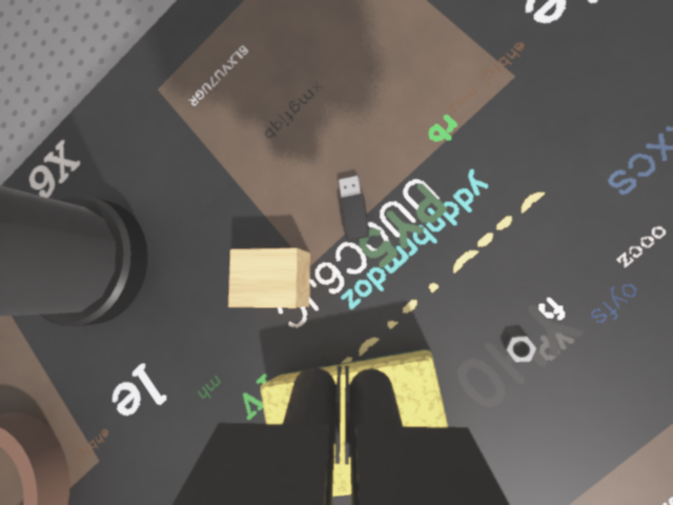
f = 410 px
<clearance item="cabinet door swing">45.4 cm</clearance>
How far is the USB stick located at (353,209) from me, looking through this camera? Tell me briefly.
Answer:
Somewhere near 24.9 cm.
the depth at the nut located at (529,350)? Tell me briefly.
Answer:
The depth is 22.3 cm.
